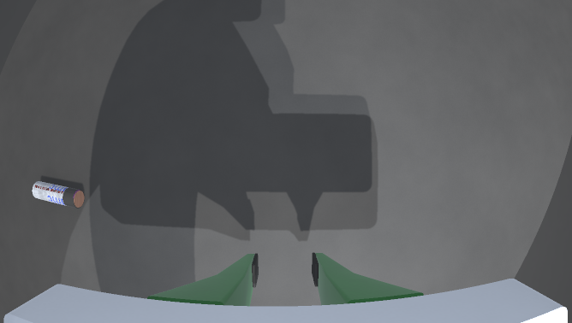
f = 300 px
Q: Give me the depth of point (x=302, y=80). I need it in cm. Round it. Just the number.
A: 19
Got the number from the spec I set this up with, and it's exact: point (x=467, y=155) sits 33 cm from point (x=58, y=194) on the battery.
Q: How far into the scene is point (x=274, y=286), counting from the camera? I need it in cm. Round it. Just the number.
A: 21
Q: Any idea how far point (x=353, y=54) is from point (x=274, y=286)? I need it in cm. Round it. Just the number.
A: 18
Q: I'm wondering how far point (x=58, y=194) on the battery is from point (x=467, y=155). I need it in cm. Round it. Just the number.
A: 33
